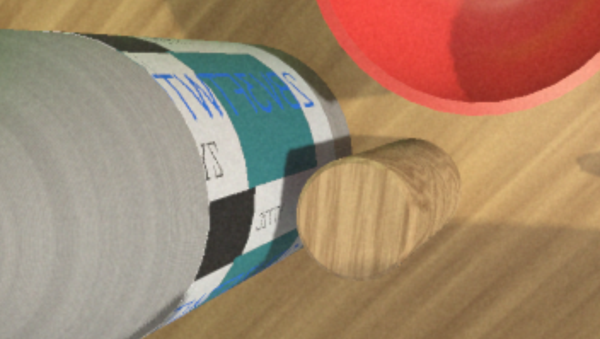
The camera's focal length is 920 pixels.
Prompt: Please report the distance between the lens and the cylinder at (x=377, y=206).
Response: 18.9 cm.

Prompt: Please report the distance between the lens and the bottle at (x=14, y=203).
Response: 13.7 cm.

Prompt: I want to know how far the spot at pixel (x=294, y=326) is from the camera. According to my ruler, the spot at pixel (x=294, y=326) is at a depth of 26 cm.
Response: 26 cm.

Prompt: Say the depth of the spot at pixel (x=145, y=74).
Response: 16.6 cm.

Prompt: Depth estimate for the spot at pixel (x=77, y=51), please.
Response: 15.6 cm.

